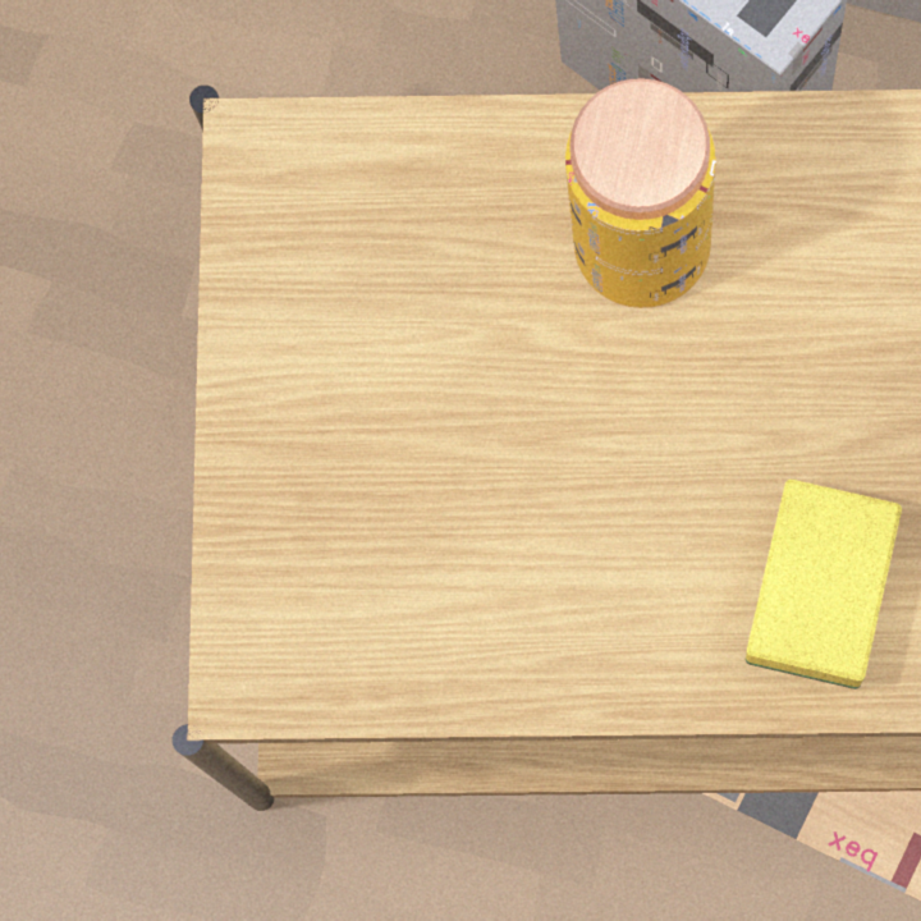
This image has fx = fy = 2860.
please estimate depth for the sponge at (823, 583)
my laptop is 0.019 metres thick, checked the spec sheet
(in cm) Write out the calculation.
True size ≈ 5.5 cm
Edges: (765, 570), (882, 597)
Size in the image = √((882 - 765)² + (597 - 570)²) = 120 px
Distance from the camera = focal length × true size / size in the image = 2860 × 5.5 / 120 = 131.1 cm
